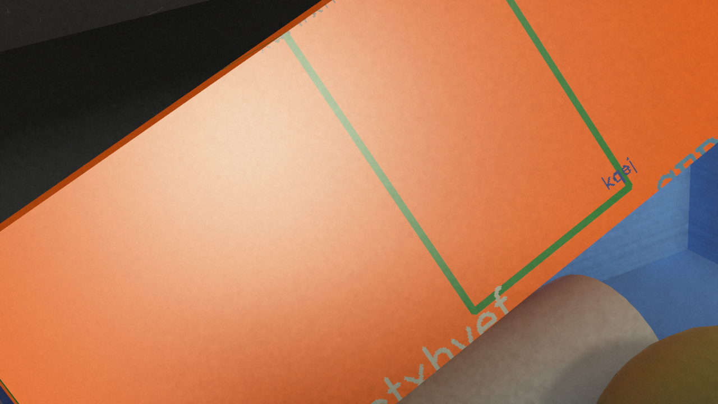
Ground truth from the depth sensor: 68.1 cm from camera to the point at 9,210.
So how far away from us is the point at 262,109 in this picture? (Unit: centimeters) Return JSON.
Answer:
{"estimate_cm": 32.1}
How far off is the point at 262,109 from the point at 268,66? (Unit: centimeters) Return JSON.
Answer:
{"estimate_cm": 1.1}
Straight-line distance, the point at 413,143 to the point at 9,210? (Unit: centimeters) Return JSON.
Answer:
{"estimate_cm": 40.2}
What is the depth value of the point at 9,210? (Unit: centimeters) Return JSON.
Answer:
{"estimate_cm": 68.1}
